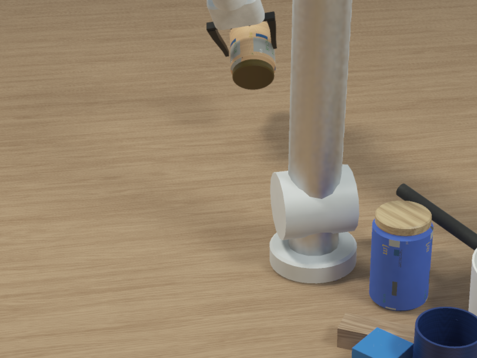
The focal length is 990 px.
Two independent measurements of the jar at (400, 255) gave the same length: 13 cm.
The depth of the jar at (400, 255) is 114 cm.
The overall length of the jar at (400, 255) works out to 13 cm.
